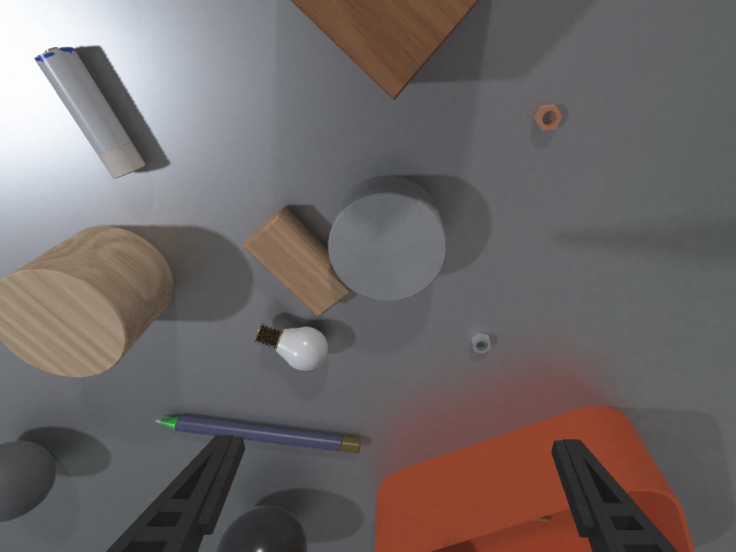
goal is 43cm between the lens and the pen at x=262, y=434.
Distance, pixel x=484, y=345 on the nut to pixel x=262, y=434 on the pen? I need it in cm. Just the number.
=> 14.1
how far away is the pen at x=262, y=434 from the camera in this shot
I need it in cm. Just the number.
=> 28.2
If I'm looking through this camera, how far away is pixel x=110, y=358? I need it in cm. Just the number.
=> 21
